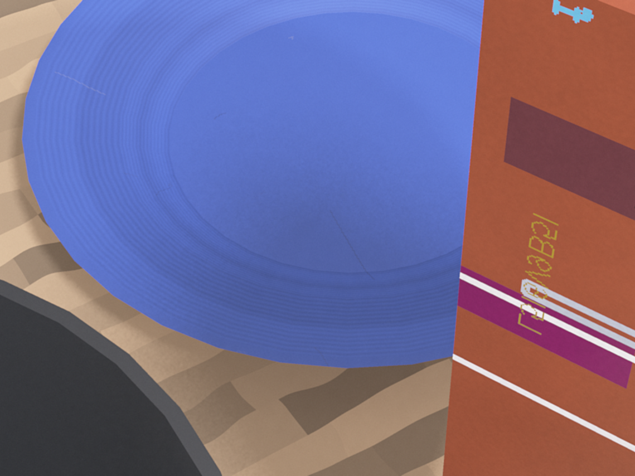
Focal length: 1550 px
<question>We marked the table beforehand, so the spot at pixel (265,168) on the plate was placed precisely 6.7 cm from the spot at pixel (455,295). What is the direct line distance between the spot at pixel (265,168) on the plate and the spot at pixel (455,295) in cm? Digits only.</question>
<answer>6.7</answer>
